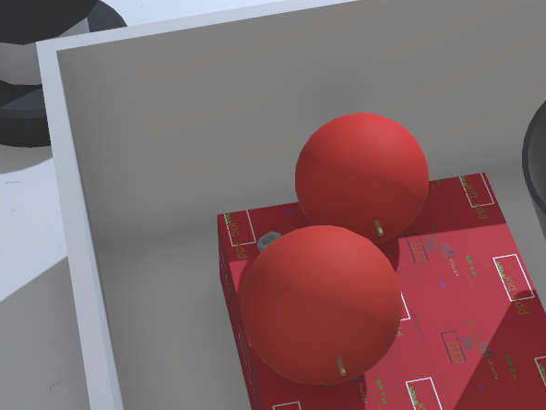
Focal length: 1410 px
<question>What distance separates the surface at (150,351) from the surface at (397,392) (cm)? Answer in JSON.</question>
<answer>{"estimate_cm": 17}</answer>
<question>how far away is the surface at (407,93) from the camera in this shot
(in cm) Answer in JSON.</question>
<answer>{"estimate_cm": 83}</answer>
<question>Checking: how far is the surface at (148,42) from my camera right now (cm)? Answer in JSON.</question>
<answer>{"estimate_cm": 76}</answer>
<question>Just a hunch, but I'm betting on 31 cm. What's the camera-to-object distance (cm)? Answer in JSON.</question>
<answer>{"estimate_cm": 76}</answer>
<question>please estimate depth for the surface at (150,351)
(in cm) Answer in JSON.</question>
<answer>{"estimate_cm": 82}</answer>
